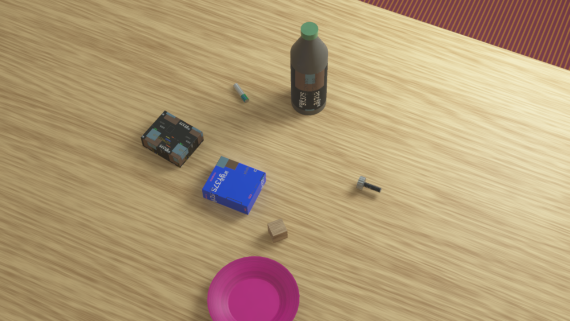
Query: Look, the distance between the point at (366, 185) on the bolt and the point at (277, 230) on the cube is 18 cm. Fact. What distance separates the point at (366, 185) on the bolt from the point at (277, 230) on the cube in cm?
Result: 18
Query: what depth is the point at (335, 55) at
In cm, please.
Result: 178
